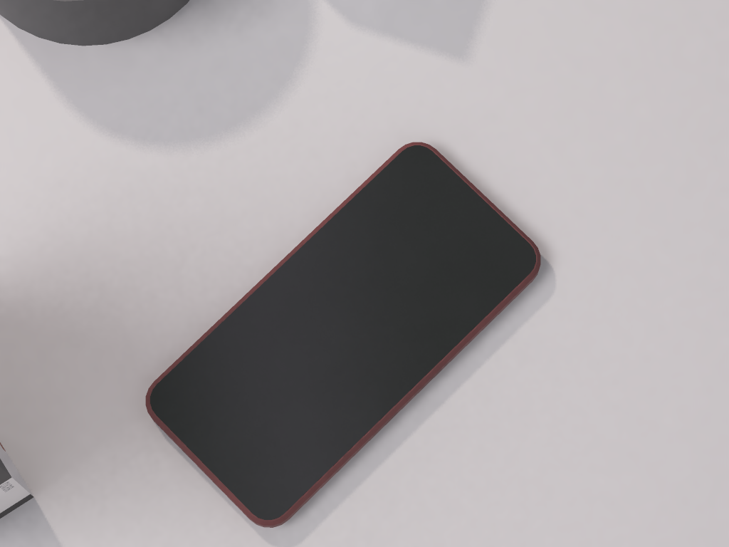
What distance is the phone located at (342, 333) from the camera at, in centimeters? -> 82.2 cm
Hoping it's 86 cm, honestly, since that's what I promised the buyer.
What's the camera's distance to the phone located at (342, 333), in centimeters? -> 82.2 cm
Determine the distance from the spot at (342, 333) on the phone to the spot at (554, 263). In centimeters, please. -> 8.9 cm
